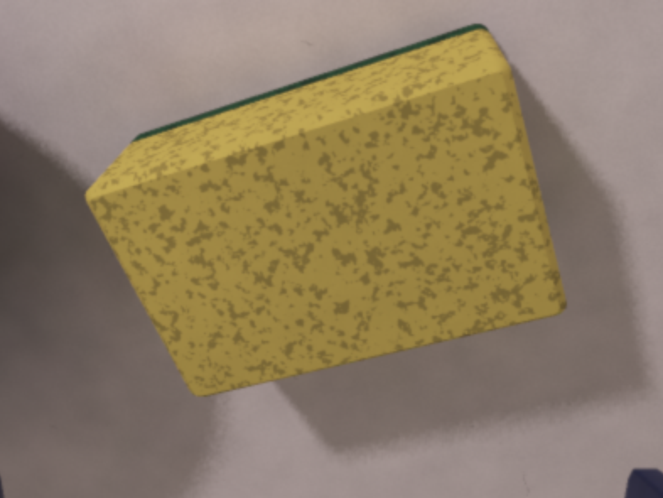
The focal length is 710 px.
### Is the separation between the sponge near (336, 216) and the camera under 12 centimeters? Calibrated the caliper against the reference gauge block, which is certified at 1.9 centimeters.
no

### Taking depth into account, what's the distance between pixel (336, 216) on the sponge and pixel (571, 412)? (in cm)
12.1 centimeters

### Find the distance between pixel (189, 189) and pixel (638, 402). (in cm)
15.9 centimeters

